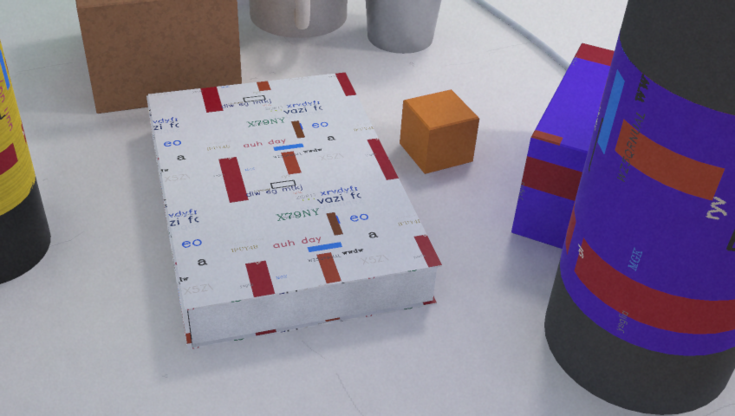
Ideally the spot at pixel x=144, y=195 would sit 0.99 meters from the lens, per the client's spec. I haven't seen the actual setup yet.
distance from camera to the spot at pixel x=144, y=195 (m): 0.474
